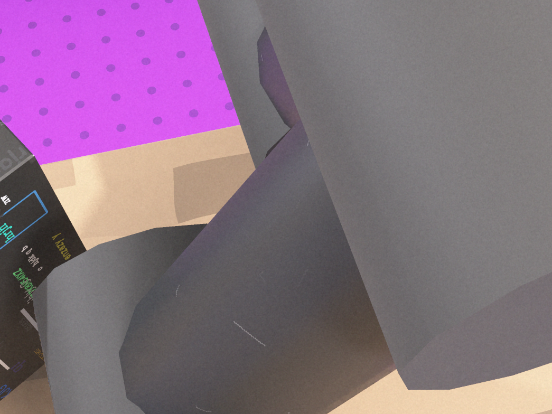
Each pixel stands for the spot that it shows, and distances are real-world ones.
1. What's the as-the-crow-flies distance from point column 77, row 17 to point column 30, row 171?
45 in
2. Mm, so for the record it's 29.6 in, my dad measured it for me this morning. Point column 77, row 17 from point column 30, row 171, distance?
29.6 in
